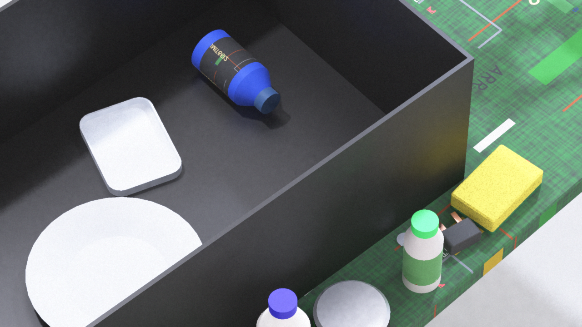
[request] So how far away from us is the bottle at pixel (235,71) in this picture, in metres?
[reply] Estimated at 2.65 meters.
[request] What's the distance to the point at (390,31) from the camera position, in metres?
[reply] The depth is 2.55 meters.
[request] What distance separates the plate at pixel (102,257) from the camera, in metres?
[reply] I'd estimate 2.55 meters.
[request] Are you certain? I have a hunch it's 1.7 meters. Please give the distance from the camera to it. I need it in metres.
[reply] 2.55 meters, roughly.
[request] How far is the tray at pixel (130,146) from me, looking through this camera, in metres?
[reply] Around 2.65 meters.
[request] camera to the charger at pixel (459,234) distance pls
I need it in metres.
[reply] It's about 2.55 meters away.
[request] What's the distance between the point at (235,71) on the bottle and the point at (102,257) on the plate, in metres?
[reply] Approximately 0.28 meters.
